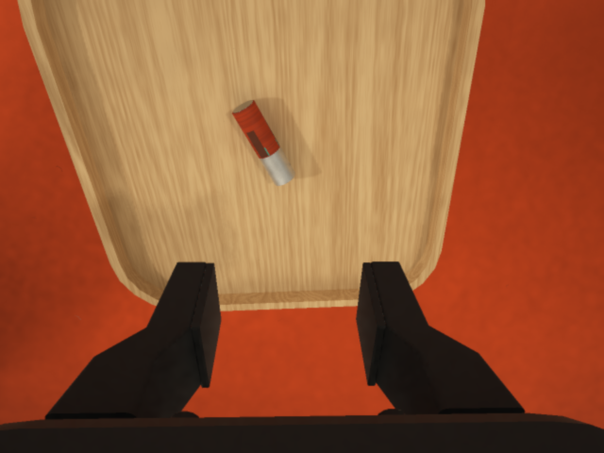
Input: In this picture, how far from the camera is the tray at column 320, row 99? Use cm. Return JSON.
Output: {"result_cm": 24.1}
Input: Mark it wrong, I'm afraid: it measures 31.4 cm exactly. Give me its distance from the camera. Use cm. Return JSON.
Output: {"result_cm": 31.4}
